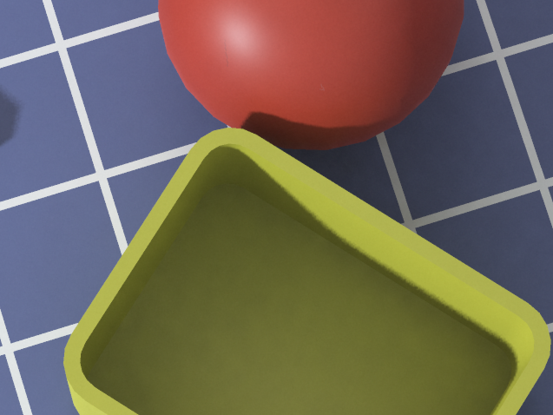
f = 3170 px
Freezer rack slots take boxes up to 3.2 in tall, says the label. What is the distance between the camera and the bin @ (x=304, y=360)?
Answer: It's roughly 35 in from the lens.
